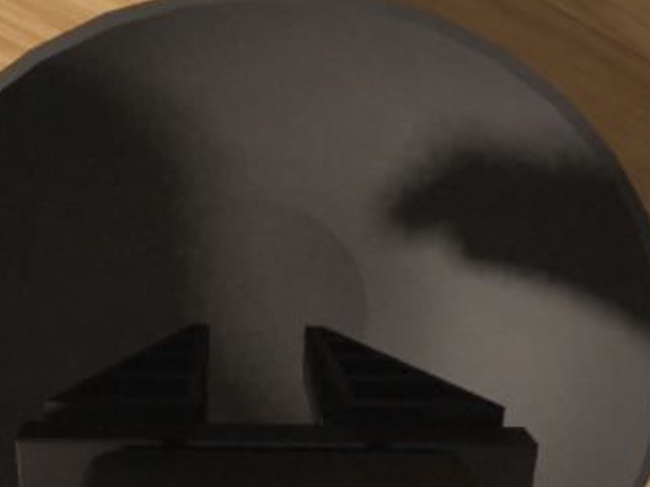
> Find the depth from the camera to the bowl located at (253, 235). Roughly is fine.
18 cm
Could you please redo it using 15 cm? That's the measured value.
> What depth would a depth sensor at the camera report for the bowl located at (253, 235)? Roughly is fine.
15 cm
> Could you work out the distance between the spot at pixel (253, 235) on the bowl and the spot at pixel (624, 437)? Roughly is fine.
9 cm
